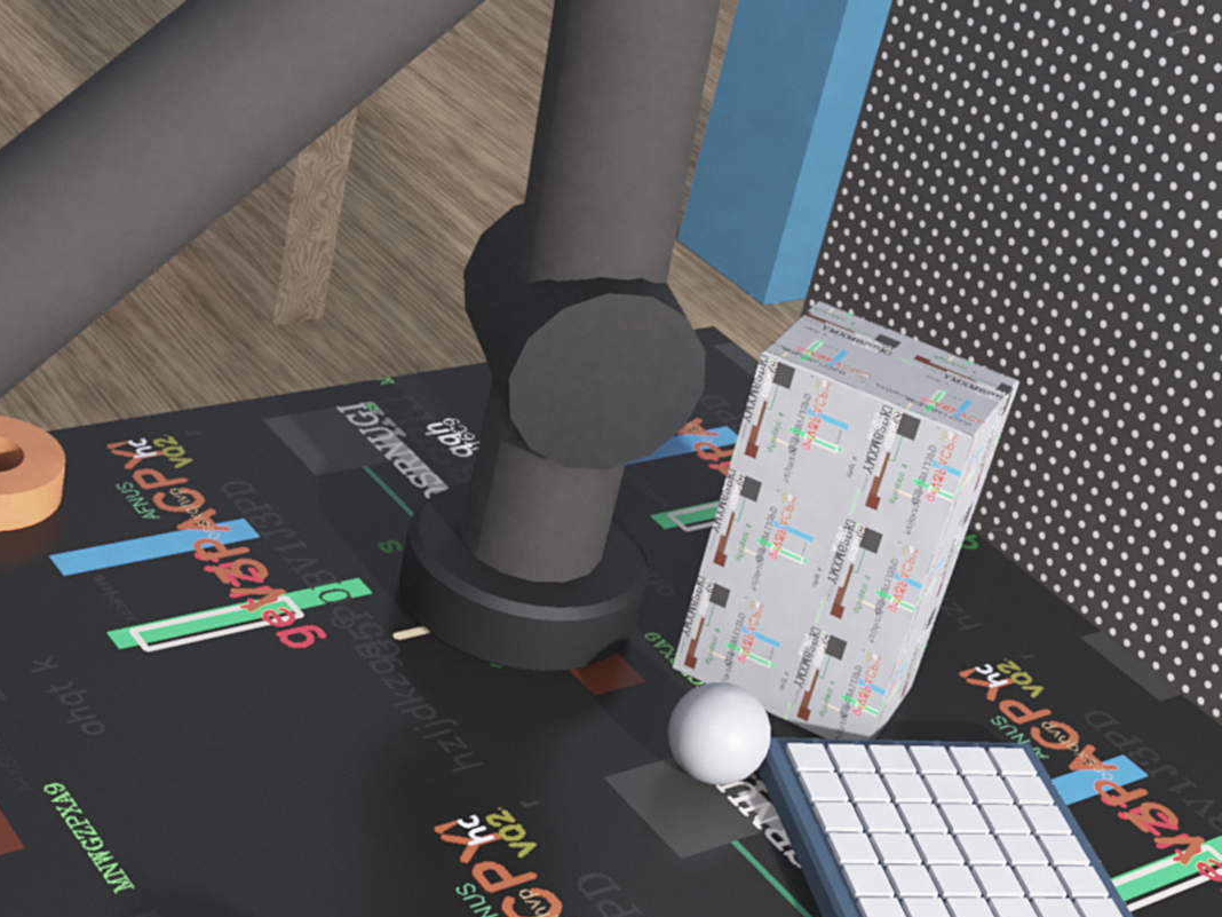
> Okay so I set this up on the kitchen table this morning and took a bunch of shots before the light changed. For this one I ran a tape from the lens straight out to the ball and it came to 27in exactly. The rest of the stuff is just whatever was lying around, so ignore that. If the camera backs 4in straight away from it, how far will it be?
31in
